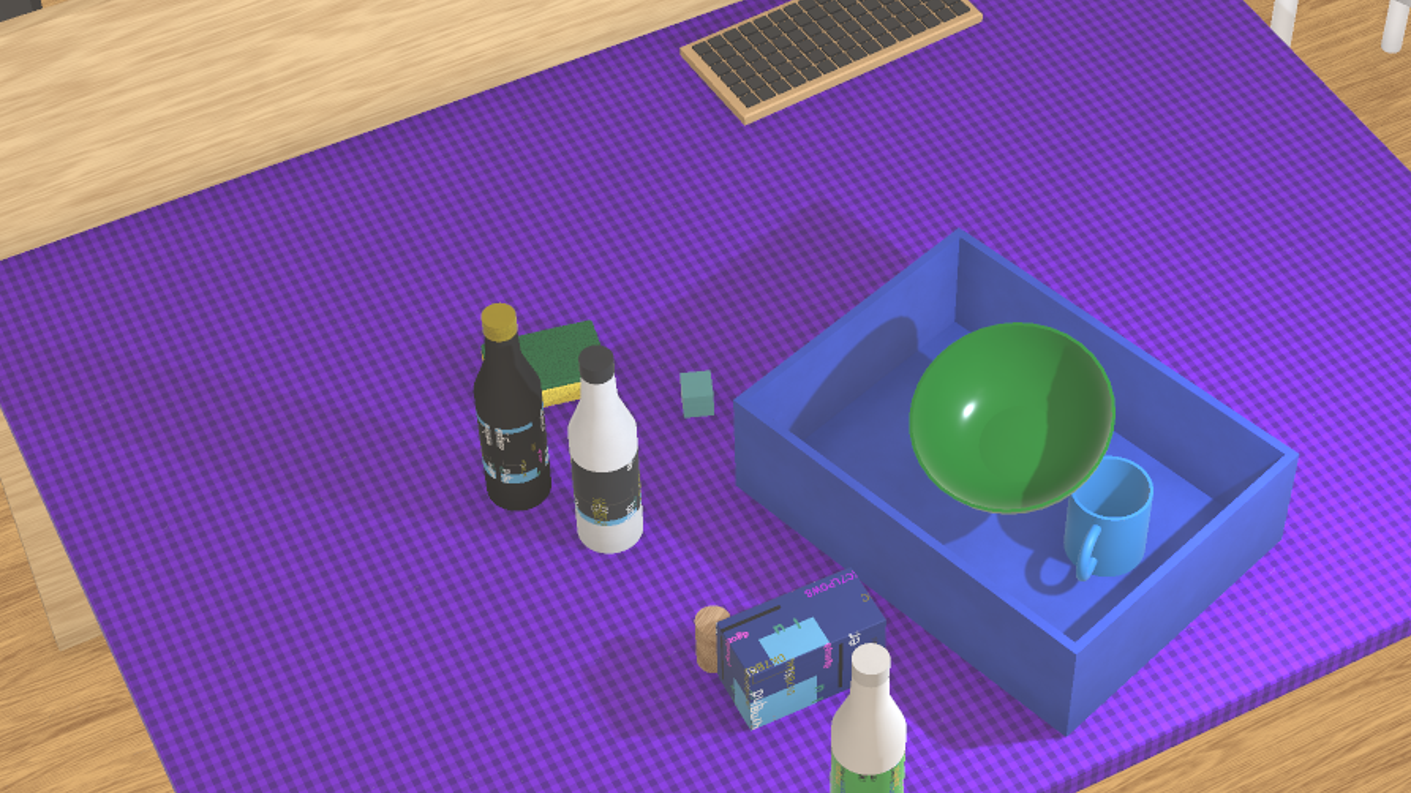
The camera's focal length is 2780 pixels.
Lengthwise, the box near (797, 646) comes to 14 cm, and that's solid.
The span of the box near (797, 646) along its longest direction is 14 cm.
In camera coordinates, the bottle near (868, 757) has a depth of 205 cm.
